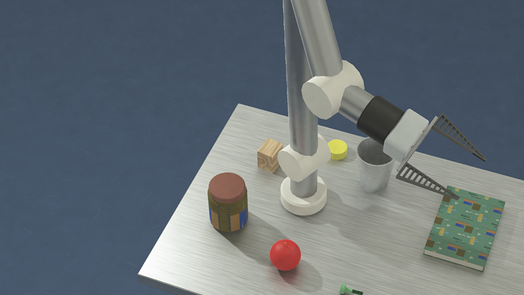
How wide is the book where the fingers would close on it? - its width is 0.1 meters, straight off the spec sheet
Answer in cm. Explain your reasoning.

True size ≈ 10.0 cm (your figure)
So the width is 10.0 cm.
